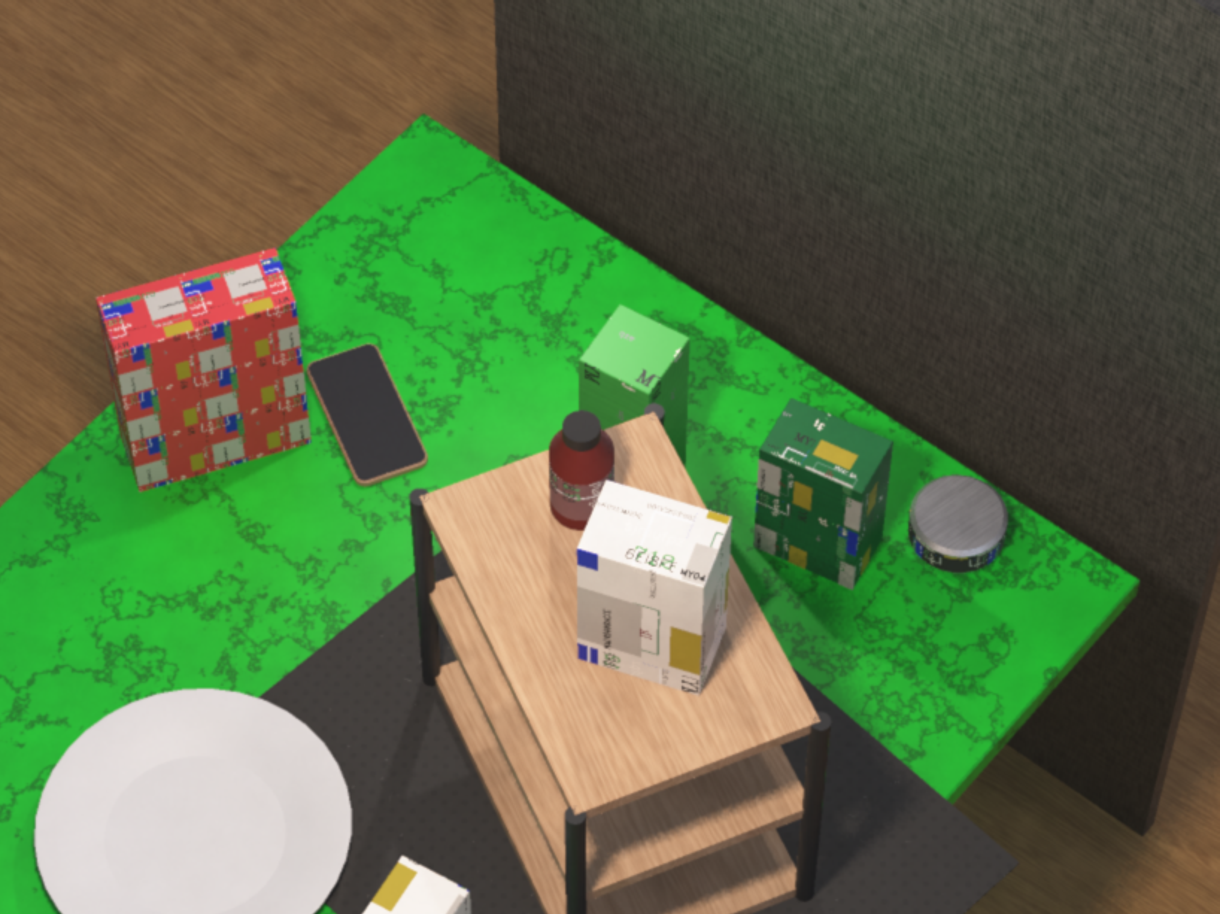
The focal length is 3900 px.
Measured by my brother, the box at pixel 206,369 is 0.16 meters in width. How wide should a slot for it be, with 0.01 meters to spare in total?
0.17 meters
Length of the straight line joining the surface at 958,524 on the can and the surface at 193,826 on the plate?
approx. 0.69 meters
